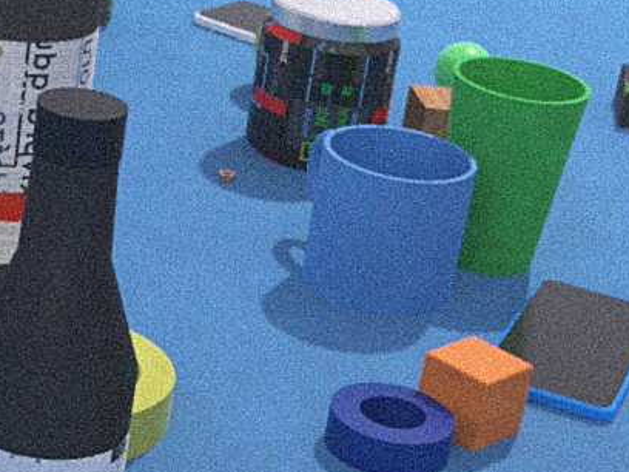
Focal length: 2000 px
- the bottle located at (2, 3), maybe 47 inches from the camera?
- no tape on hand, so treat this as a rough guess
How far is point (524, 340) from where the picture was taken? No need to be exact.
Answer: 42 inches
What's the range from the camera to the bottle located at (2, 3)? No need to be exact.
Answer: 36 inches
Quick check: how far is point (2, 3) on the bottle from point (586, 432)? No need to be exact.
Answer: 14 inches
